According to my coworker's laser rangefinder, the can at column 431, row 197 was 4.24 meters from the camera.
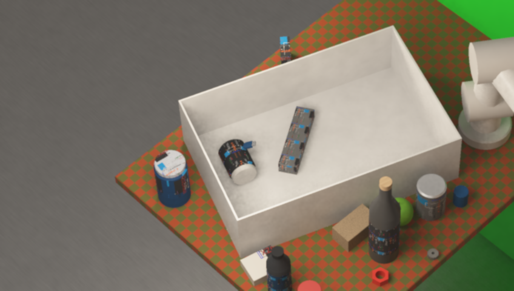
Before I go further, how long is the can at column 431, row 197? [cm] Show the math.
Distance = 424.0 cm (from the question)
Edge pixels: (429, 221), (432, 173)
Apparent span = sqrt((432 - 429)^2 + (221 - 173)^2) = 48 px
Focal length ≈ 1700 px
Real span = distance * apparent span / focal length = 424.0 * 48 / 1700 = 12.0 cm
